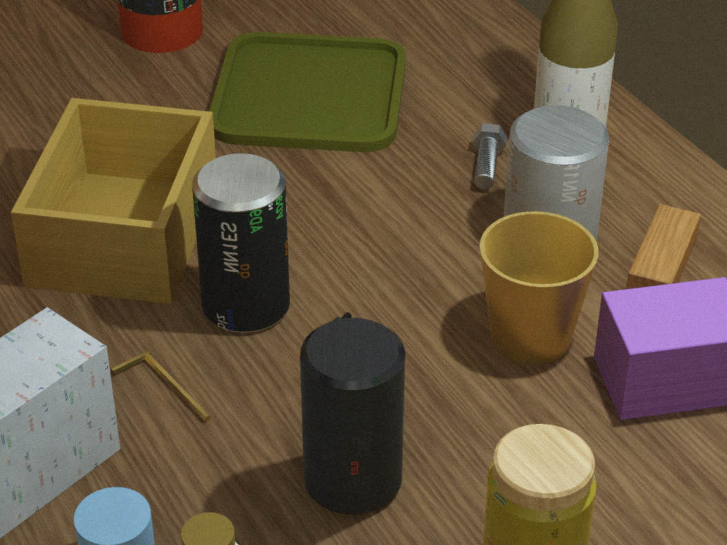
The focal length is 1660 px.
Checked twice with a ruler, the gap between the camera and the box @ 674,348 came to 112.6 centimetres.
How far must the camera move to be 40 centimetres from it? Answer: 72.6 centimetres
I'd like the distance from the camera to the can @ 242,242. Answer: Around 117 centimetres
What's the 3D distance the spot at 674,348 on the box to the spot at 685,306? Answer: Around 4.4 centimetres
